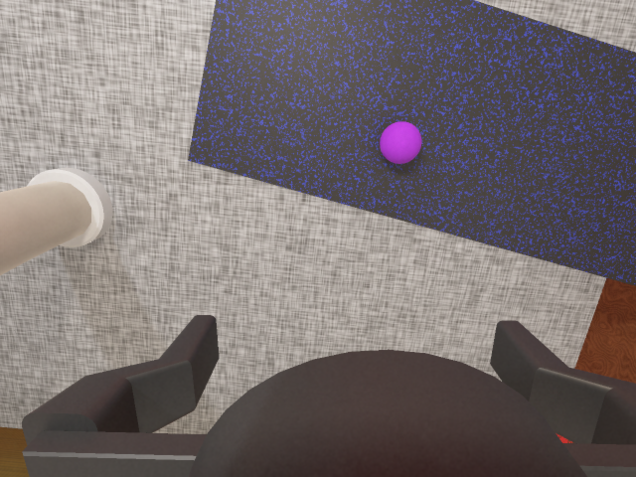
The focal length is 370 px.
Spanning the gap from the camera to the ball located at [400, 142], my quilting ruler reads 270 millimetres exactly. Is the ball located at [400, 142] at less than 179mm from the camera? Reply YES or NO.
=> NO
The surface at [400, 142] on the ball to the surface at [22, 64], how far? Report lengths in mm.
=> 298
